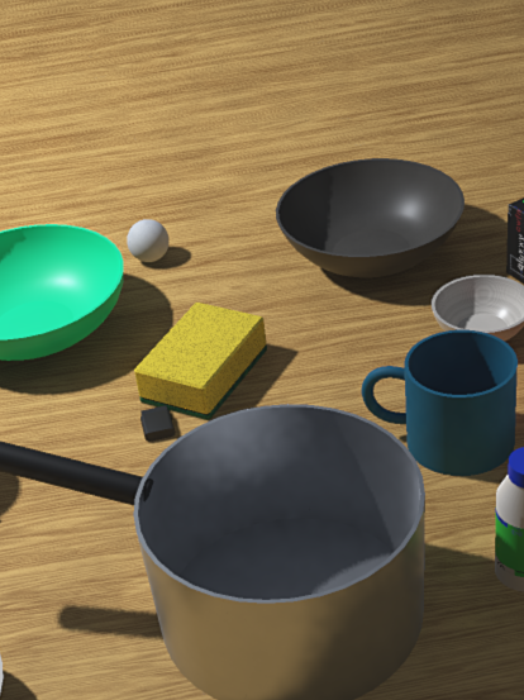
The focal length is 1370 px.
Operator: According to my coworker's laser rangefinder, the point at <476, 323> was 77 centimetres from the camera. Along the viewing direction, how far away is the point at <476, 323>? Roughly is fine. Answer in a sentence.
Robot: The camera is 77 centimetres from the point at <476, 323>.
